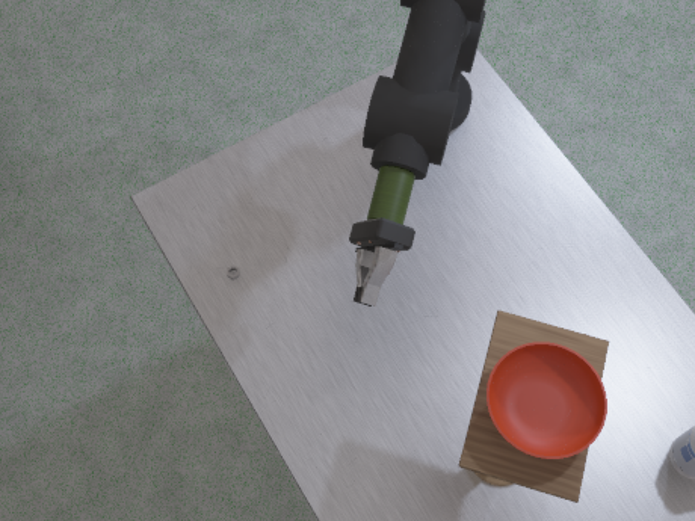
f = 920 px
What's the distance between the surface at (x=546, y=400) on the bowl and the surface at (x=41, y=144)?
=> 1676 mm.
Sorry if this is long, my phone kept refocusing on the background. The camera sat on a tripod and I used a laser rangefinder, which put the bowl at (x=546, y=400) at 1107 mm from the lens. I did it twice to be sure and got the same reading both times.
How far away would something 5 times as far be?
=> 5535 mm.
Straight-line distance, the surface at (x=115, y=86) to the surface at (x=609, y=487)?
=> 1668 mm.
